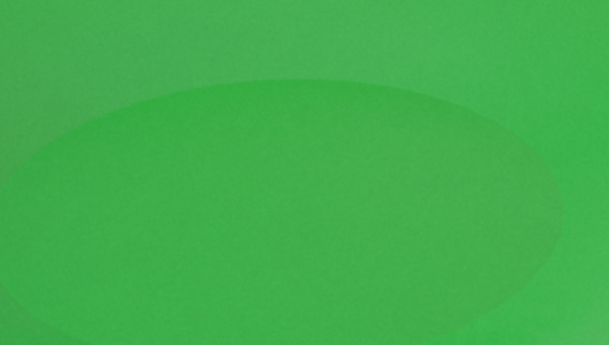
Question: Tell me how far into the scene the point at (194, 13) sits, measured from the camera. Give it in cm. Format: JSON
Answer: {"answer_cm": 42.1}

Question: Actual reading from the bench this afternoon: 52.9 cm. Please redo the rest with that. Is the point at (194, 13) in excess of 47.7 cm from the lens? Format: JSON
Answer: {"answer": true}

